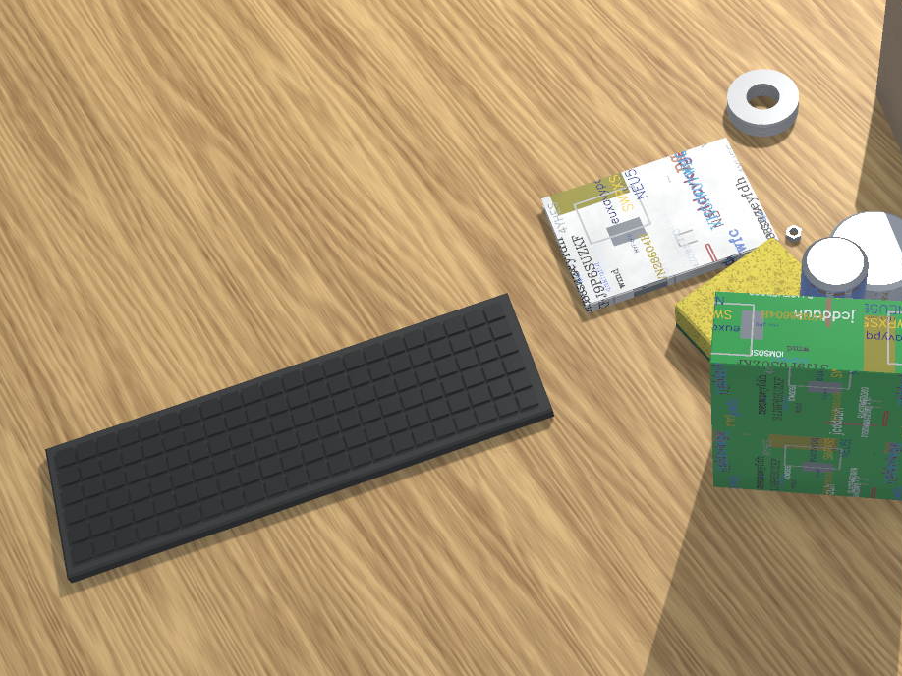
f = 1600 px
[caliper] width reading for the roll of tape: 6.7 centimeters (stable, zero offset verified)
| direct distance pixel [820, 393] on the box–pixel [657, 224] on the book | 33.7 centimeters. |
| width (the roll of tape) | 6.7 centimeters. |
